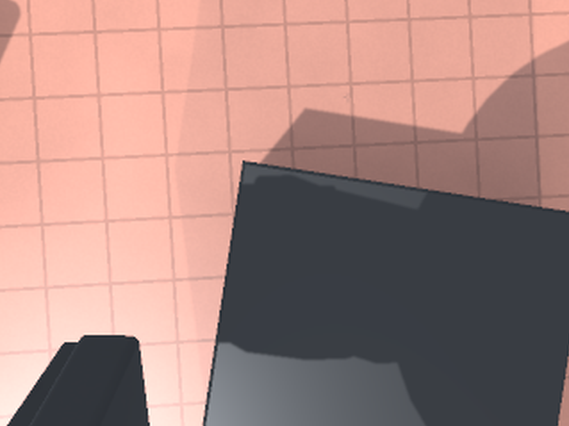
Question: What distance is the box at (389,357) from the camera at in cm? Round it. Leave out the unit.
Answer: 20

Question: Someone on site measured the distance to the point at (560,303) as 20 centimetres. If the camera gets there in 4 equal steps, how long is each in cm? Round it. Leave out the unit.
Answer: 5

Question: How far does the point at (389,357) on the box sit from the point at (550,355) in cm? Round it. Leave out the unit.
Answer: 4

